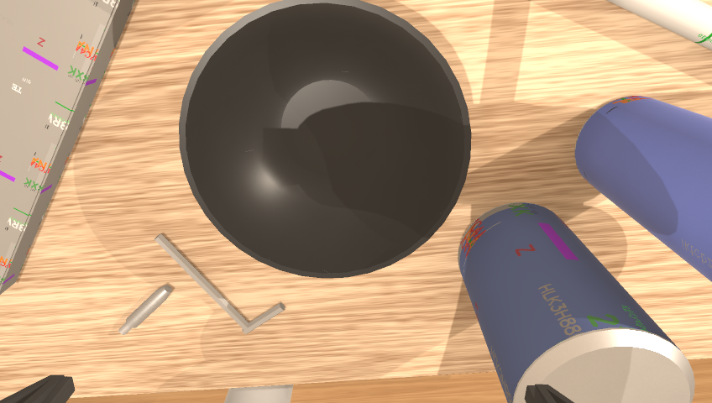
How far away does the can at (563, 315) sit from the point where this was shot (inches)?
7 inches
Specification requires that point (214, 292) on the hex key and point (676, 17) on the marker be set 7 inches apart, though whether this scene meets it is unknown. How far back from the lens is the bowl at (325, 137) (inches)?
10 inches
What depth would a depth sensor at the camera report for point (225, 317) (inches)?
12 inches
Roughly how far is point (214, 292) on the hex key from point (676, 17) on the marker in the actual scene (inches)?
11 inches
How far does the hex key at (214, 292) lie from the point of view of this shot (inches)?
12 inches
